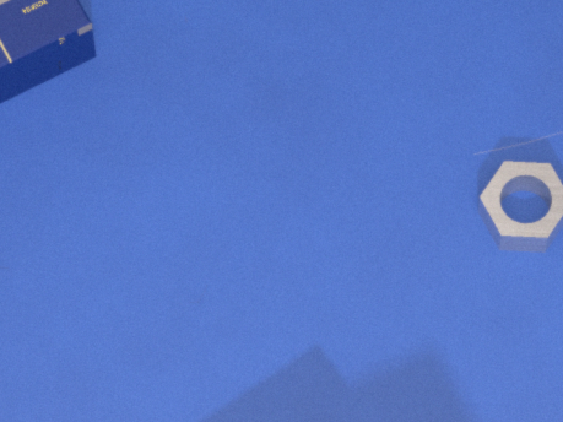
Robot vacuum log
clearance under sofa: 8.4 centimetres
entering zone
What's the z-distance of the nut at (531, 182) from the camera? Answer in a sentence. It's about 117.5 centimetres away.
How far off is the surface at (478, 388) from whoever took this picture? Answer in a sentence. The depth is 115.8 centimetres.
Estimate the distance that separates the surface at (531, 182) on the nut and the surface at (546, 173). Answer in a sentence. That's roughly 0.7 centimetres.
